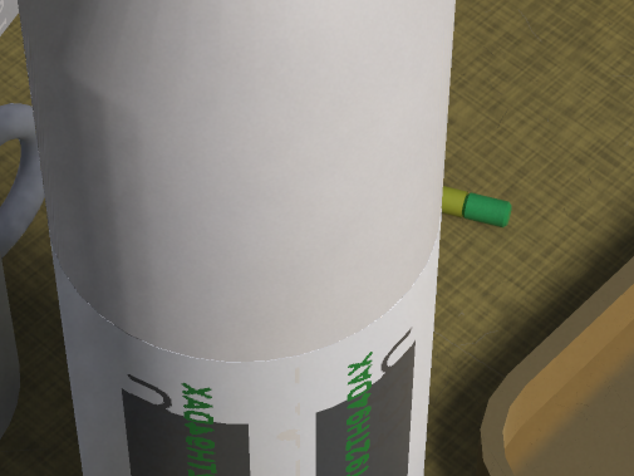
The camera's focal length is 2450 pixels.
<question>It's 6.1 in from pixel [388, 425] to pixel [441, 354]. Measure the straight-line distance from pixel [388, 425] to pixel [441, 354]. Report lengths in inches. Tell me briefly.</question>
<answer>Straight-line distance, pixel [388, 425] to pixel [441, 354]: 6.1 in.</answer>
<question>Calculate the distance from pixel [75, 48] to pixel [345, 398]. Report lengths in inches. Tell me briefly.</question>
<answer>The distance from pixel [75, 48] to pixel [345, 398] is 5 in.</answer>
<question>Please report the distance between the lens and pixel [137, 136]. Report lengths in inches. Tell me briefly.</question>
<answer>The range from the camera to pixel [137, 136] is 19.6 in.</answer>
